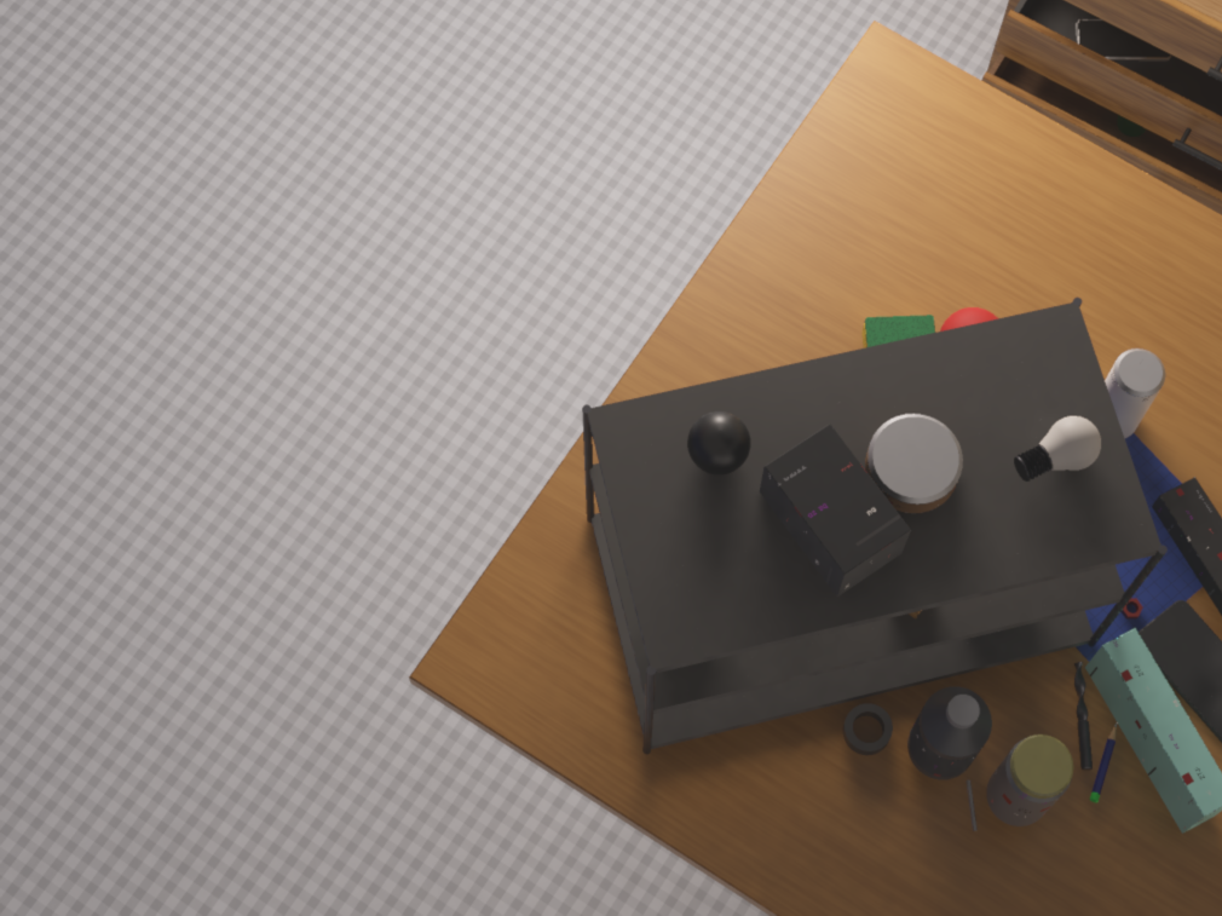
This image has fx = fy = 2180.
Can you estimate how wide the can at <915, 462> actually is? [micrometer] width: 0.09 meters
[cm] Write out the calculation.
Actual size = 9.0 cm (given)
Answer: 9.0 cm
